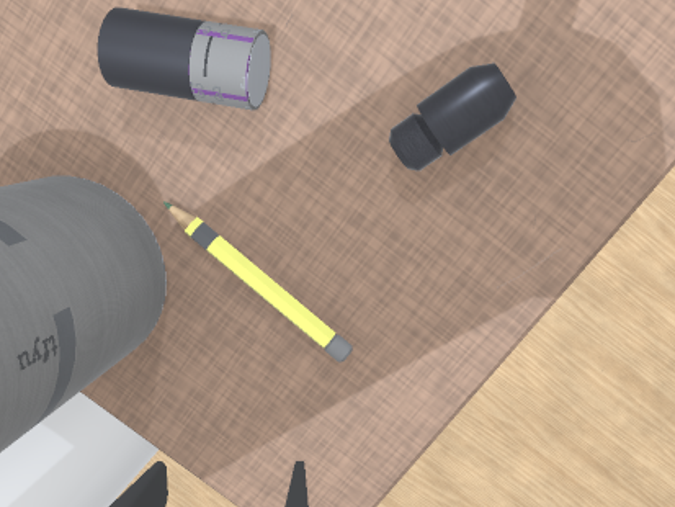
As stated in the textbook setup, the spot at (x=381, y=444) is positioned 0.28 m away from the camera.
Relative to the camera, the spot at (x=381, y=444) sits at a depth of 0.28 m.
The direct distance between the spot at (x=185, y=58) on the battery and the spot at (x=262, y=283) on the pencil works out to 0.08 m.
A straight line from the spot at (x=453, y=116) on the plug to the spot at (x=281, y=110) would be 0.07 m long.
